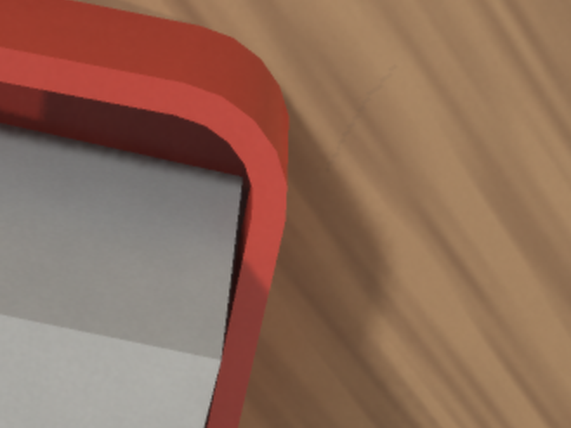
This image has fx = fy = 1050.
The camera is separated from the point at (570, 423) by 21.1cm.
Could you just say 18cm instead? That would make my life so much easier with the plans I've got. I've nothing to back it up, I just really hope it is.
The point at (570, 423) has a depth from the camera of 21.1cm.
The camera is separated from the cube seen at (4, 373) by 13.5cm.
